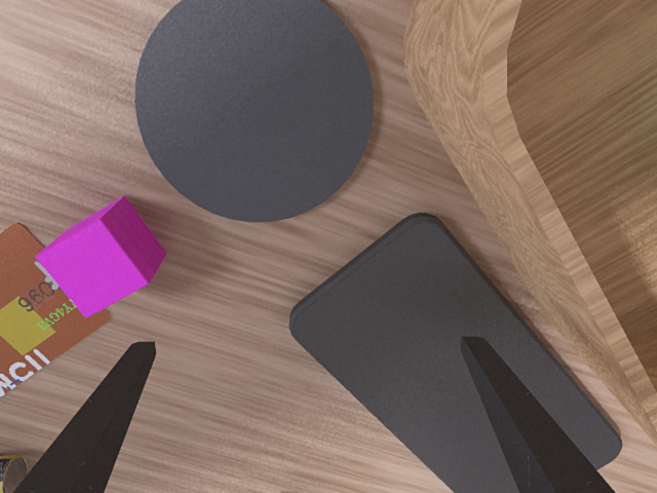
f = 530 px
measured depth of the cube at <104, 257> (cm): 18
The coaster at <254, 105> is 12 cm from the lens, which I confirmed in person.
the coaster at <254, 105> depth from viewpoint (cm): 12
